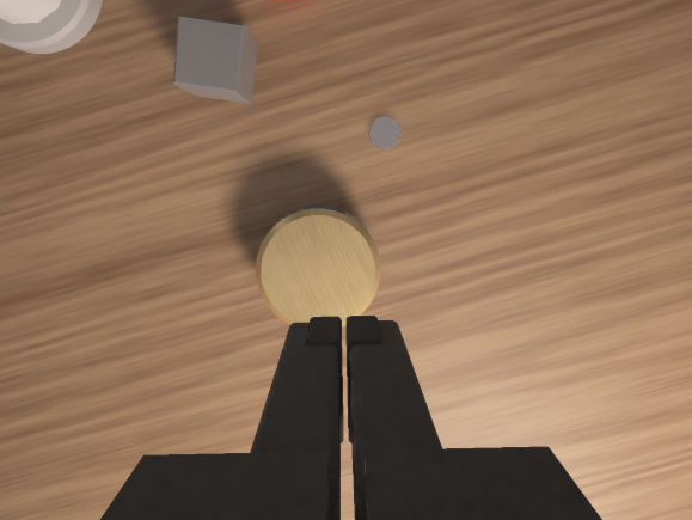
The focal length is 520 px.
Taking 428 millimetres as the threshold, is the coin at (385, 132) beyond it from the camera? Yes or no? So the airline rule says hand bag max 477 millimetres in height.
No.
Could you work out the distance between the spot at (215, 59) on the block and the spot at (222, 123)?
67 millimetres.
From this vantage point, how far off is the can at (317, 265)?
346 millimetres.
